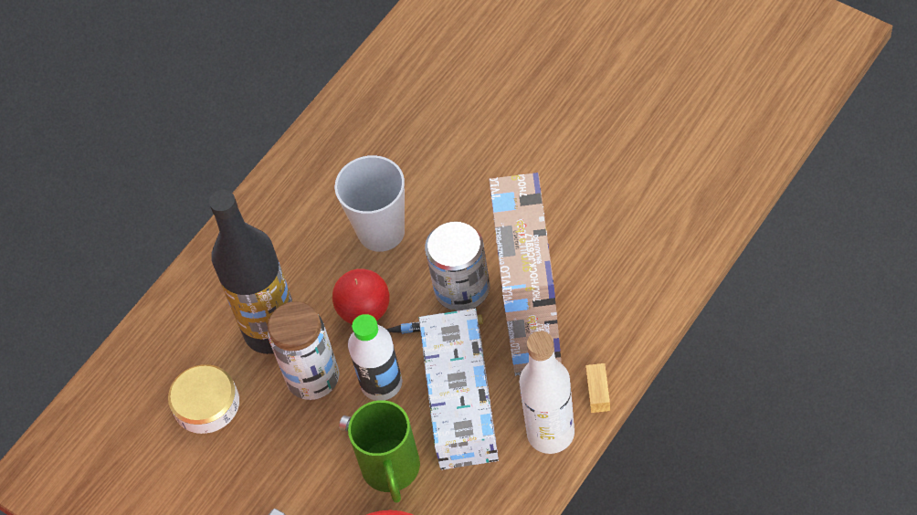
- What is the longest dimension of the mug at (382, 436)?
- 0.12 meters
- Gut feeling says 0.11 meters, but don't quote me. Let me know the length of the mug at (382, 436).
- 0.12 meters
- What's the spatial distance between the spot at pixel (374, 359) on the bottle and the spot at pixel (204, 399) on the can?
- 0.24 meters
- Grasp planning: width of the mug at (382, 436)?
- 0.07 meters
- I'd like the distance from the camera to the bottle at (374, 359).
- 2.12 meters
